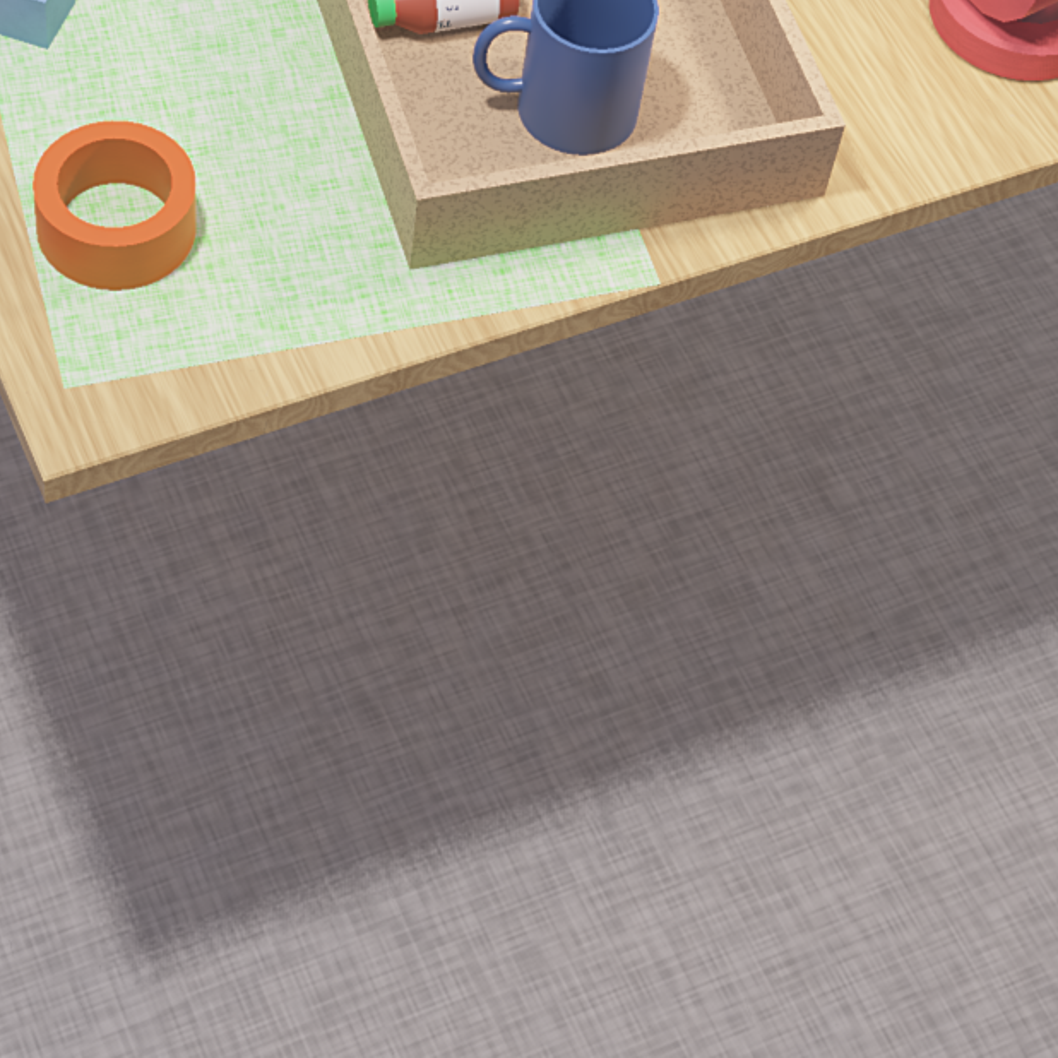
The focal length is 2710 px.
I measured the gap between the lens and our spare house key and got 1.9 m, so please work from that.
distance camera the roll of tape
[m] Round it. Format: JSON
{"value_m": 1.8}
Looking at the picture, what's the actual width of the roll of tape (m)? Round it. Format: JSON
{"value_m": 0.1}
